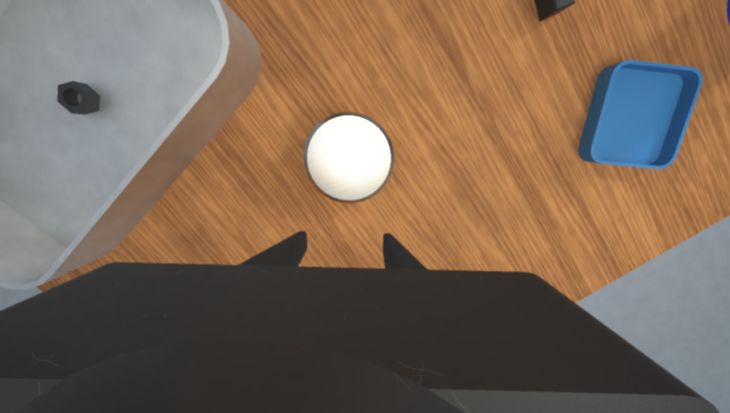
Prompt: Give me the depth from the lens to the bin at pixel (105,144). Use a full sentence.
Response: The bin at pixel (105,144) has a depth from the camera of 0.279 m.

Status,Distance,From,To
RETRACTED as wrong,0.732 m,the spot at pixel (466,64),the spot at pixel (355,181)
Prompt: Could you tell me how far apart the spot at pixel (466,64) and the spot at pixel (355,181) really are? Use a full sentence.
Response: The spot at pixel (466,64) and the spot at pixel (355,181) are 0.158 m apart.

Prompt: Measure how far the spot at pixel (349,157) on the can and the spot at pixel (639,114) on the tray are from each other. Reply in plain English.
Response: Straight-line distance, the spot at pixel (349,157) on the can to the spot at pixel (639,114) on the tray: 0.3 m.

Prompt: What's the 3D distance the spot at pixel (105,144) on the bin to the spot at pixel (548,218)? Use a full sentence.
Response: Between the spot at pixel (105,144) on the bin and the spot at pixel (548,218), the distance is 0.475 m.

